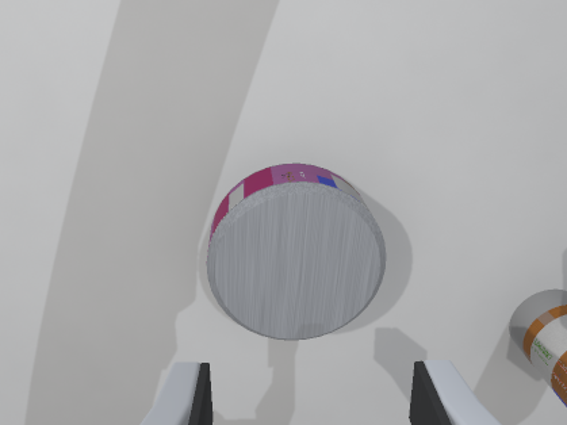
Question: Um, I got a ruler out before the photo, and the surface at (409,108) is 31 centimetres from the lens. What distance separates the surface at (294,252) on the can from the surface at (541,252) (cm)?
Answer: As the crow flies, the surface at (294,252) on the can to the surface at (541,252) is 20 centimetres.

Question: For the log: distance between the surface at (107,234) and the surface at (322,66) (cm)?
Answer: The surface at (107,234) and the surface at (322,66) are 19 centimetres apart.

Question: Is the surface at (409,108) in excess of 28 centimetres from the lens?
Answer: yes

